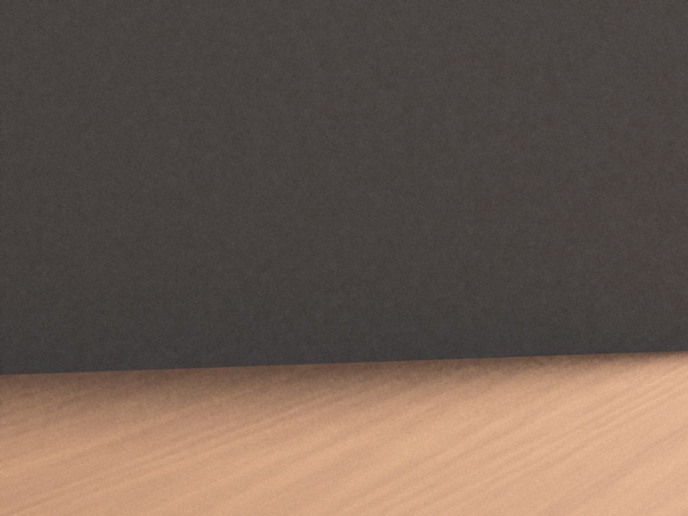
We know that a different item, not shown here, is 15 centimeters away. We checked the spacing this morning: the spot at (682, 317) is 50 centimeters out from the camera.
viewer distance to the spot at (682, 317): 50 centimeters
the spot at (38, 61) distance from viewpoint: 45 centimeters
